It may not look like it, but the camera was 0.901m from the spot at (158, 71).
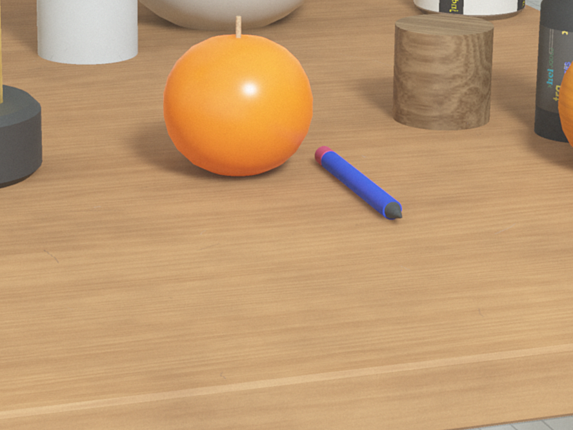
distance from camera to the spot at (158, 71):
0.901m.
